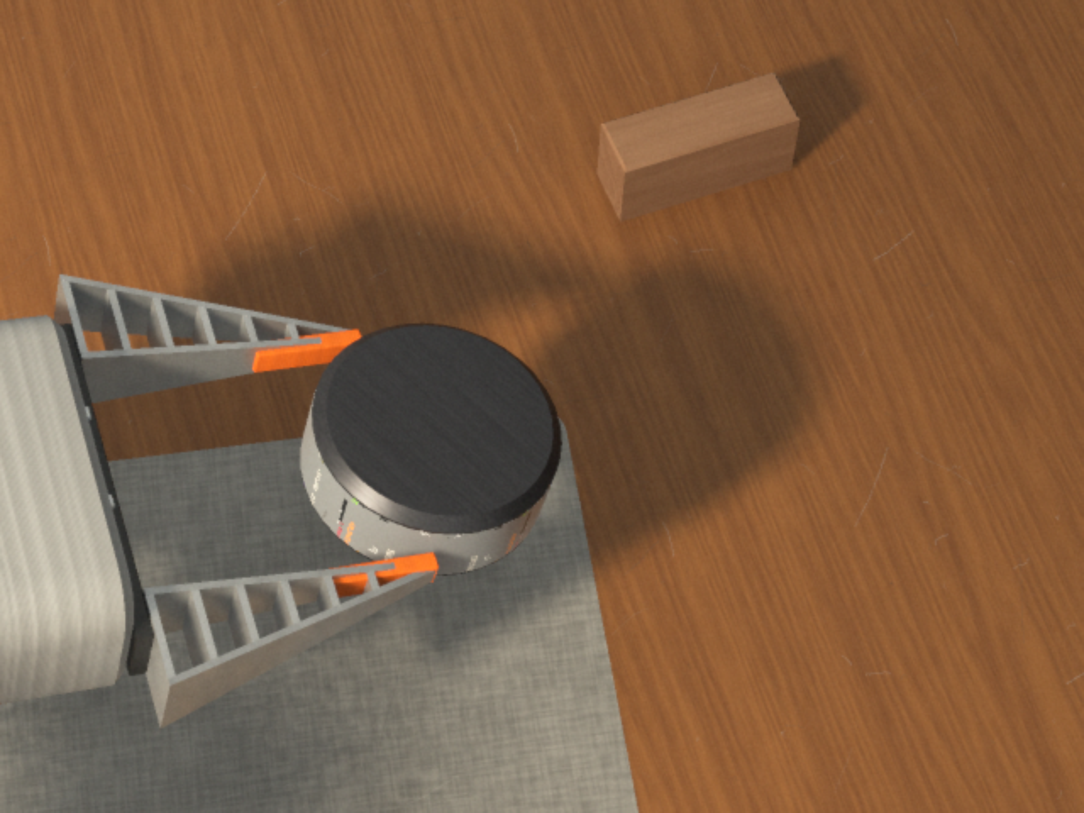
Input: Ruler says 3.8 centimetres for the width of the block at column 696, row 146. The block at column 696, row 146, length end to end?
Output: approx. 7.8 centimetres
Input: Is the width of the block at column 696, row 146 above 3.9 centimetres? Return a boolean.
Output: false
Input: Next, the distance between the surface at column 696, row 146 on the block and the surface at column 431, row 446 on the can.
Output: approx. 21.6 centimetres
